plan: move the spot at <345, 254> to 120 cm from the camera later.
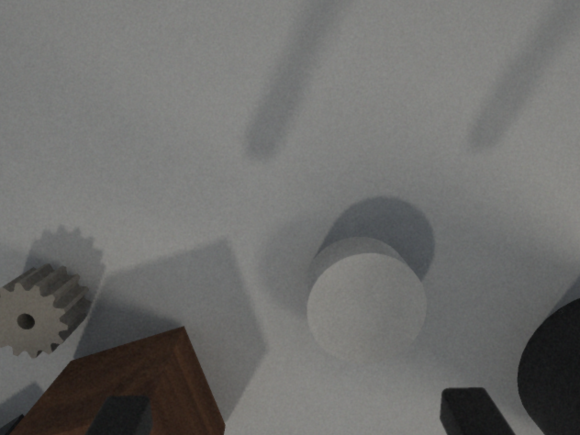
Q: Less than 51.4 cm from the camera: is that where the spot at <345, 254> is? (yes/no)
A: yes
